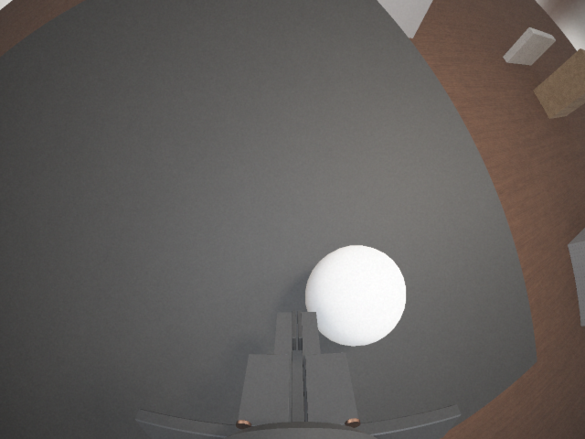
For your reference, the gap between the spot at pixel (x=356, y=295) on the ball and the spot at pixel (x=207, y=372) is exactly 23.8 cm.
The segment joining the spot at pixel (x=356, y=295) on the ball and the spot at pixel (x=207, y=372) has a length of 23.8 cm.
